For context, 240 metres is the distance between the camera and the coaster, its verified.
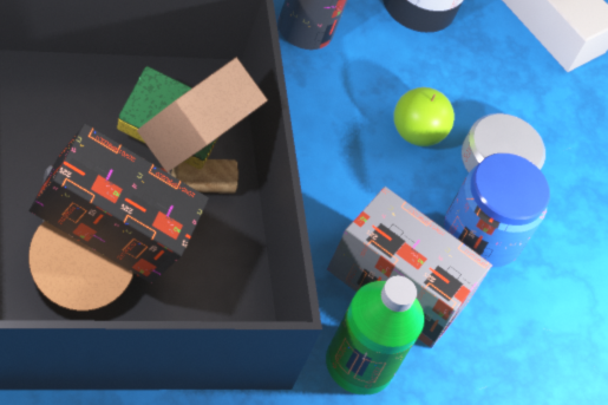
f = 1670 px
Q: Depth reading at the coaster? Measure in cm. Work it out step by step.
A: 240 metres can't be right, so I'll go by the picture.
True size ≈ 6.1 cm
Edge pixels: (55, 303), (88, 247)
Apparent size = √((88 − 55)² + (303 − 247)²) = 65 px
Distance from the camera = focal length × true size / apparent size = 1670 × 6.1 / 65 = 156.7 cm
